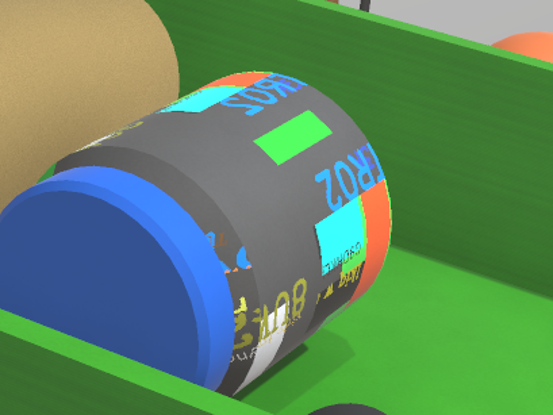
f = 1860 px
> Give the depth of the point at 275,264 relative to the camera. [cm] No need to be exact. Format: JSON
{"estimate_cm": 46}
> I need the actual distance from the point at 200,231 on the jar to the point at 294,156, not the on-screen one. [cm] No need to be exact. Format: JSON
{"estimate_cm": 5}
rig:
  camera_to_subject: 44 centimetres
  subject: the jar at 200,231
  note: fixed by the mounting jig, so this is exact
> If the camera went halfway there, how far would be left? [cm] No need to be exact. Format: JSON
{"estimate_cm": 22}
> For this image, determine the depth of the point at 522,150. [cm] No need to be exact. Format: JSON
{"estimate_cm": 57}
